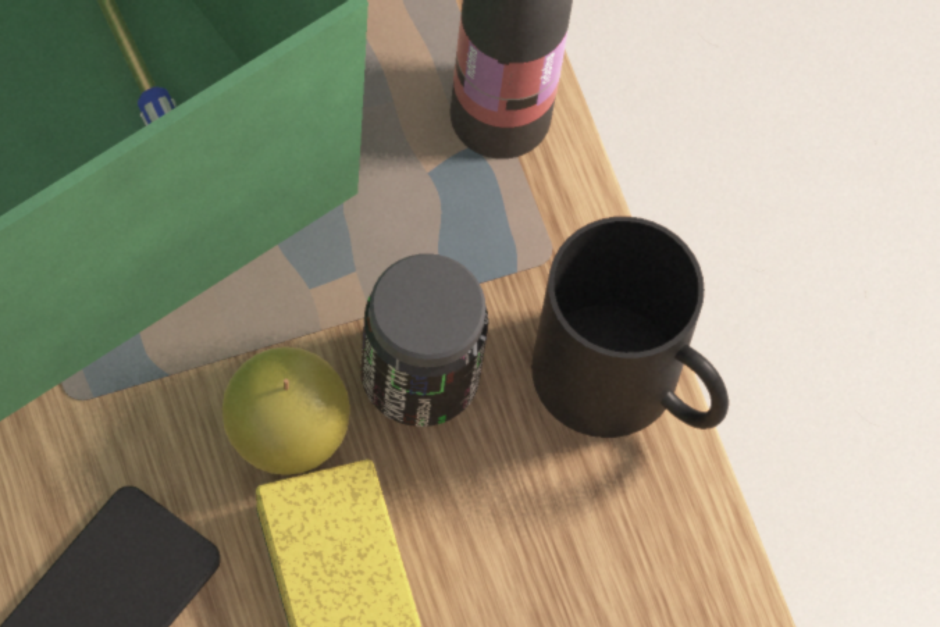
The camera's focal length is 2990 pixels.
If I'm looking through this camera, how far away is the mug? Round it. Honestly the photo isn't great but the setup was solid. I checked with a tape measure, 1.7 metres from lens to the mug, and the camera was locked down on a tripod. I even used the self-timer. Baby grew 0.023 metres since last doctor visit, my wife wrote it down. 1.7 metres
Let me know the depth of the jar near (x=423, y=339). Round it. 1.6 metres
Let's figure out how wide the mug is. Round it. 0.1 metres
